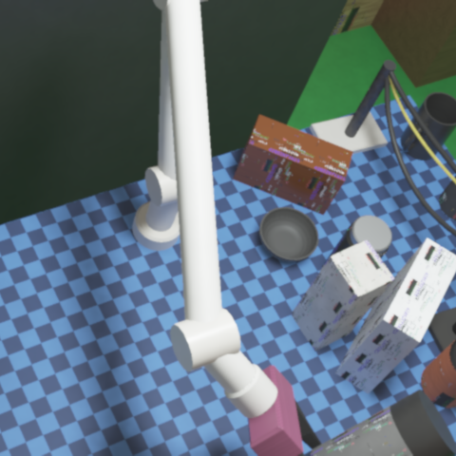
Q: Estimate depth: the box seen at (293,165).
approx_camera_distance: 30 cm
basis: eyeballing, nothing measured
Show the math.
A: Physical span ≈ 16.2 cm
Opposite edges: (245, 146), (342, 184)
Apparent span = √((342 − 245)² + (184 − 146)²) = 104 px
Focal length ≈ 970 px
Distance from the camera = focal length × physical span ÷ apparent span = 970 × 16.2 ÷ 104 = 151.1 cm
